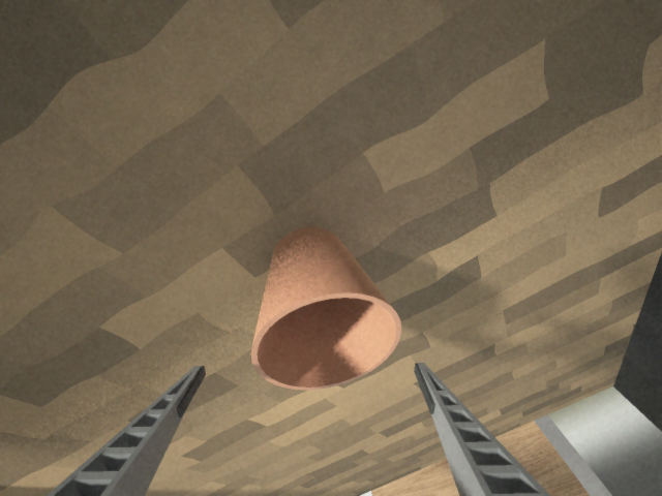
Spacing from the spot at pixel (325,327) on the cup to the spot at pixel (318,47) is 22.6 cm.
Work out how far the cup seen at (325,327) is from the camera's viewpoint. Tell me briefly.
The depth is 25.8 cm.
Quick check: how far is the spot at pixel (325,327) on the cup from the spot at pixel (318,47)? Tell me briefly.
22.6 cm
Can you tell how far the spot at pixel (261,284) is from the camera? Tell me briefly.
The depth is 28.5 cm.
